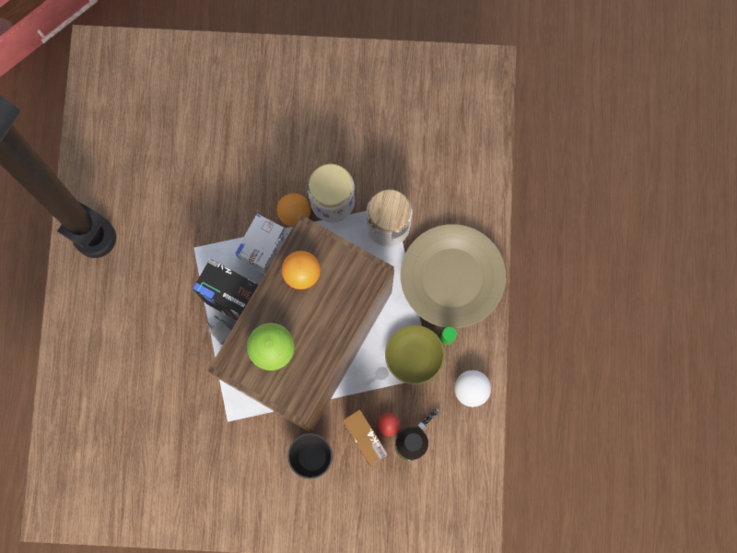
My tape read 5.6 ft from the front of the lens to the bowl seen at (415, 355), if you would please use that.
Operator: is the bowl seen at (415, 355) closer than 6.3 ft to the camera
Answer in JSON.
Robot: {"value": true}
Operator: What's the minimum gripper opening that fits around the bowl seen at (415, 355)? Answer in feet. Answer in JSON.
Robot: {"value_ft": 0.3}
